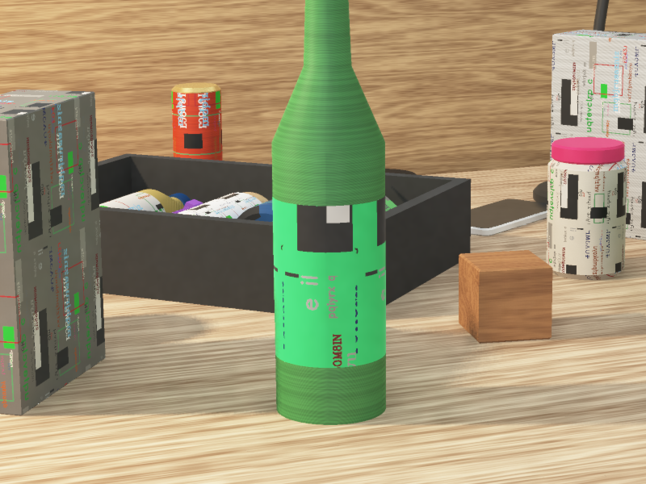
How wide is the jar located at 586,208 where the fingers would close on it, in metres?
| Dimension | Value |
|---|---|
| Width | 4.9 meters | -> About 0.07 meters, going by the photo. Is 4.9 meters a typo?
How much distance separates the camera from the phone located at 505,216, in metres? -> 1.78 meters.
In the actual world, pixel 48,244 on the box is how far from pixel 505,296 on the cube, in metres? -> 0.36 meters.
